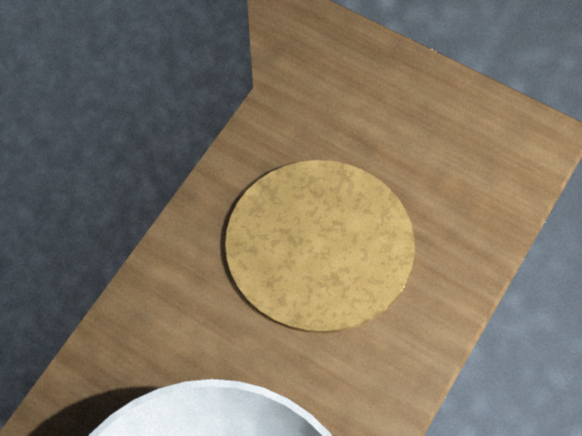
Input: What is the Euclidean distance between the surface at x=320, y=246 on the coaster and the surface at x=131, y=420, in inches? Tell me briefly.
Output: Looks like 5.3 in.
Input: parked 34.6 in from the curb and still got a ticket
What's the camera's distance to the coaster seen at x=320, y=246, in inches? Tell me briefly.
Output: Around 17.9 in.
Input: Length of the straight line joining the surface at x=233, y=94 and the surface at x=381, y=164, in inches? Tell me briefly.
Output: 3.6 in or so.
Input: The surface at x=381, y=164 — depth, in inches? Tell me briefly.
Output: Somewhere near 19 in.
